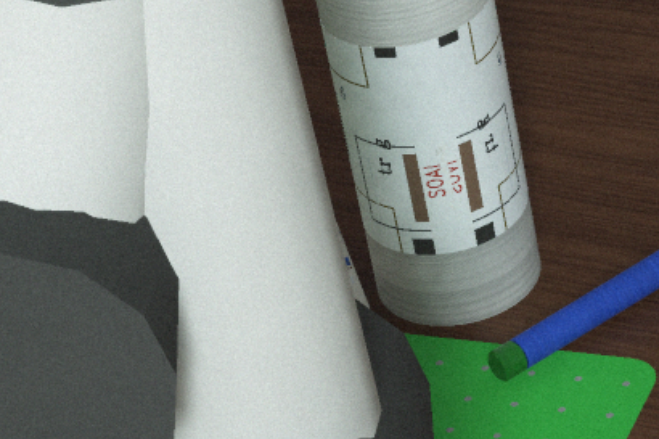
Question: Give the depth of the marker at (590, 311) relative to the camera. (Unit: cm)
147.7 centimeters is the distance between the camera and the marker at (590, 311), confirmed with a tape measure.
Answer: 147.7 centimeters

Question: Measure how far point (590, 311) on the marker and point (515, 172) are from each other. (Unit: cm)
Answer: 7 centimeters

